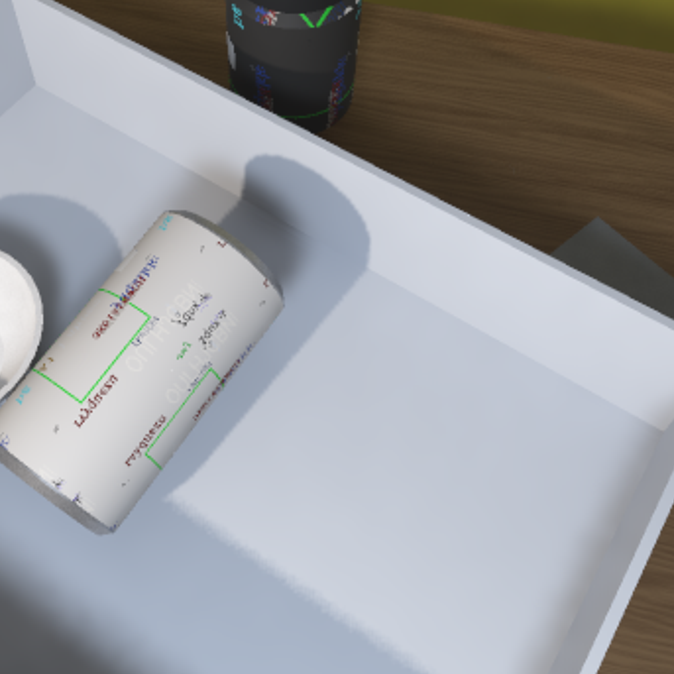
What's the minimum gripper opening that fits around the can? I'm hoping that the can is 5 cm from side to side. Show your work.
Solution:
Depth: about 38.6 cm
Endpoints: (75, 319), (201, 413)
Span in pixels = sqrt((201 - 75)^2 + (413 - 319)^2) = 157 px
Focal length: about 980 px
True span = depth * span in pixels / focal length = 38.6 * 157 / 980 = 6.2 cm
